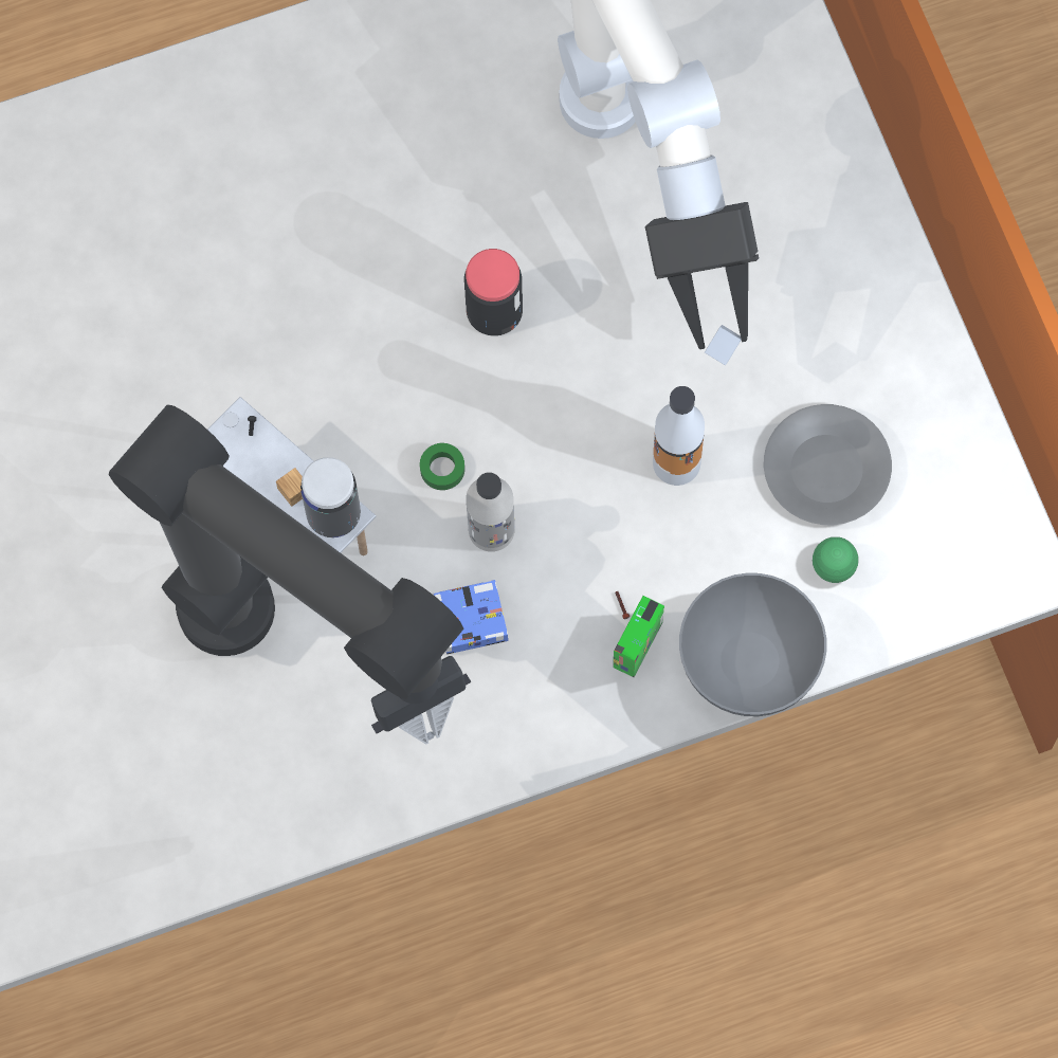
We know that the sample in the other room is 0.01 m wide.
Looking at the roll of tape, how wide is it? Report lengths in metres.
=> roughly 0.05 m
